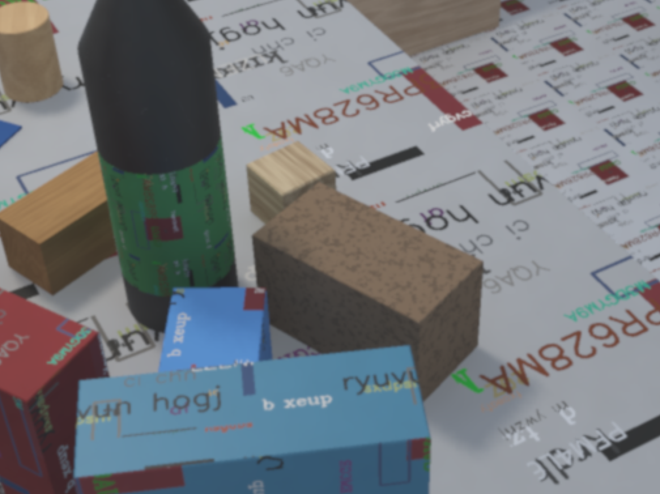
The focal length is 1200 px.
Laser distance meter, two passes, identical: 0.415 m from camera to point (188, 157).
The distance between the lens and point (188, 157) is 0.415 m.
